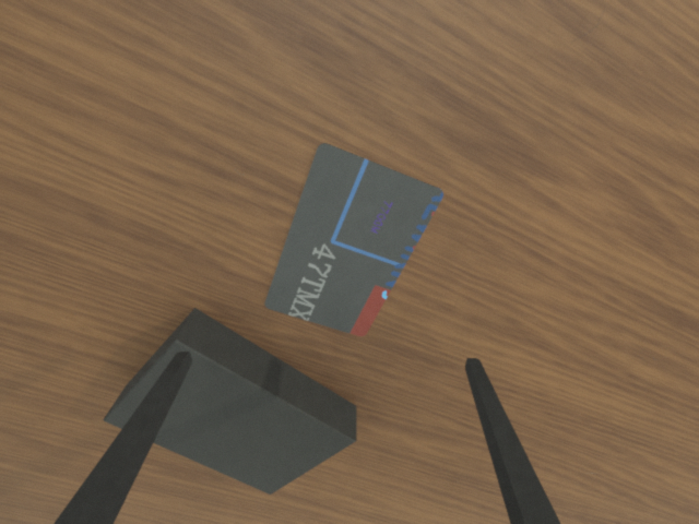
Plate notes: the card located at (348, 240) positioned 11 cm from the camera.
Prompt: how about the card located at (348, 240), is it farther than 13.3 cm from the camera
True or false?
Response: false

